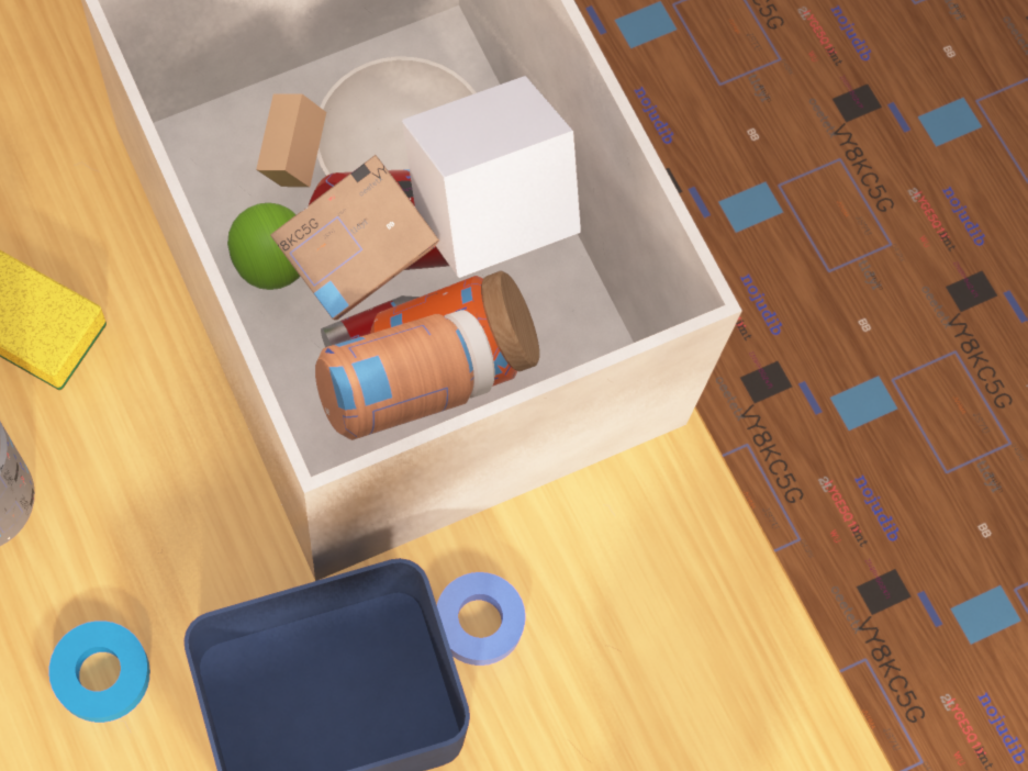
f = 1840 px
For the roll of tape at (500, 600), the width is 5.8 cm.
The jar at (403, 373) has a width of 6.2 cm.
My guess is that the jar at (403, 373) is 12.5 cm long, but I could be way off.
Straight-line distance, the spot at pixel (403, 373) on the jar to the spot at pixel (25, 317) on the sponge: 33.2 cm.
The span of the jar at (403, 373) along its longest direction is 11.7 cm.
